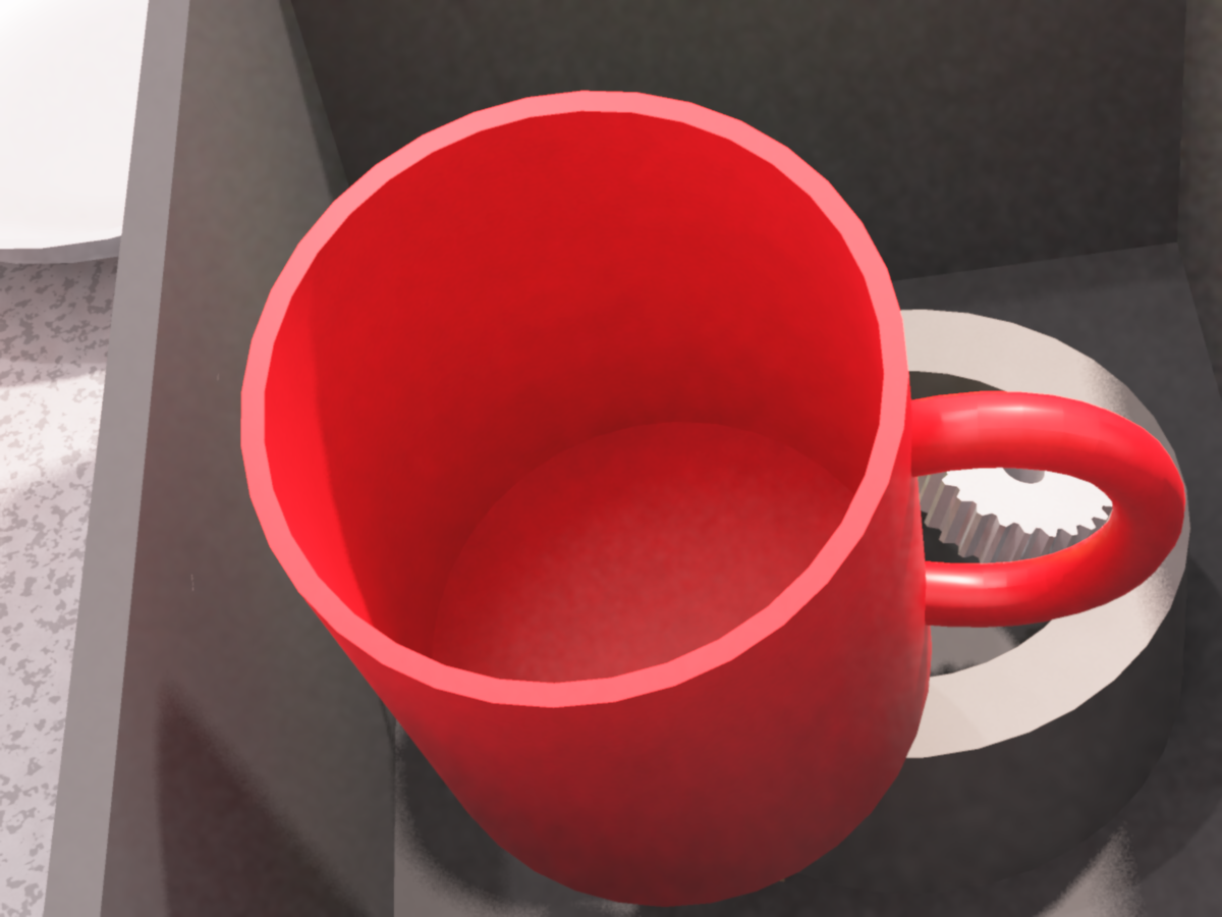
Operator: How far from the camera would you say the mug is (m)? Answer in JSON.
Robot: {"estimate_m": 0.418}
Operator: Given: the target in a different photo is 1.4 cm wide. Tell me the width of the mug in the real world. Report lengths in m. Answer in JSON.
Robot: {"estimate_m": 0.087}
